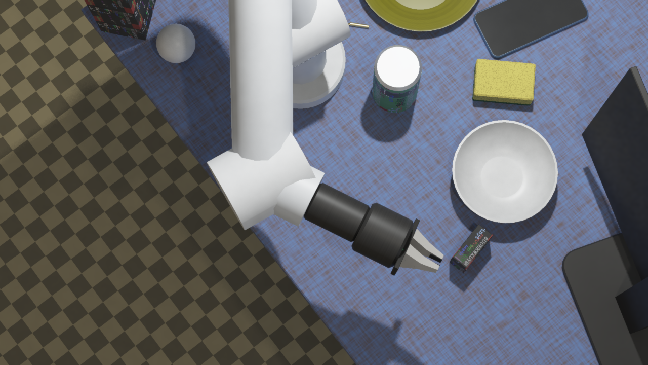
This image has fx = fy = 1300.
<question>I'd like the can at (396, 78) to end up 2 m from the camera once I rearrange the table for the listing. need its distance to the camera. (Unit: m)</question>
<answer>1.79</answer>
